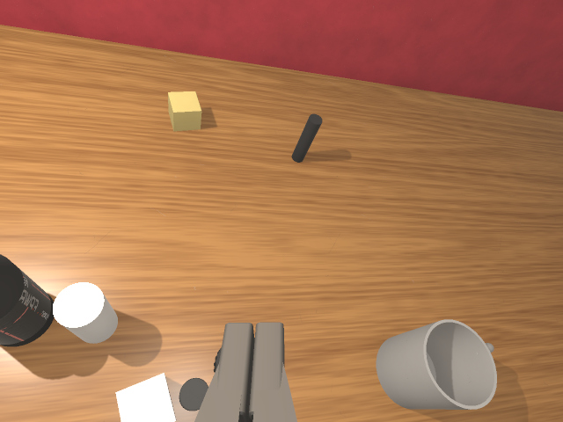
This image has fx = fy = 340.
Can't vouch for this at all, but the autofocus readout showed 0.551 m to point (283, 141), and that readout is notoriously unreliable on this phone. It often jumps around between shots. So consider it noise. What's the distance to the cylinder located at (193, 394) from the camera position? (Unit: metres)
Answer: 0.323 m
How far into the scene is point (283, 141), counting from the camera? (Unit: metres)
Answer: 0.572 m
